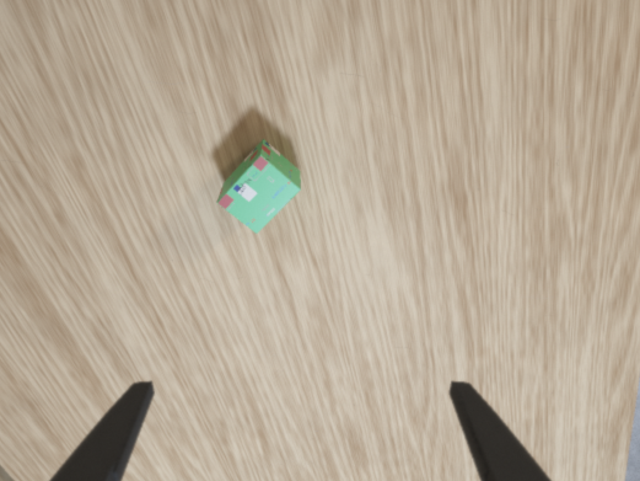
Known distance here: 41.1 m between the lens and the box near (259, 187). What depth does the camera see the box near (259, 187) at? 41.1 m can't be right. It looks like about 41.1 cm.
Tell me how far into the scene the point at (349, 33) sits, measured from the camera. 40 cm
